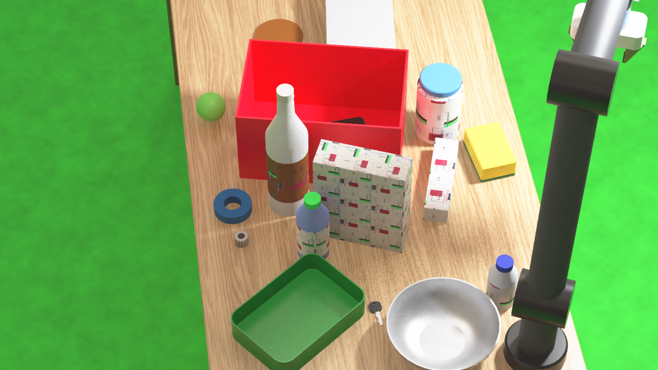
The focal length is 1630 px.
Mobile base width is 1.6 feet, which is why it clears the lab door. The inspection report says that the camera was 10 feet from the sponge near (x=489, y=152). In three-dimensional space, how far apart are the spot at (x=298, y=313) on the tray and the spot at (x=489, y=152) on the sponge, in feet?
approx. 1.6 feet

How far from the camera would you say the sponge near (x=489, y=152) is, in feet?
10 feet

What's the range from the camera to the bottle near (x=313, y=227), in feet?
approx. 9.4 feet

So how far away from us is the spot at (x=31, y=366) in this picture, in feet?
approx. 12.2 feet

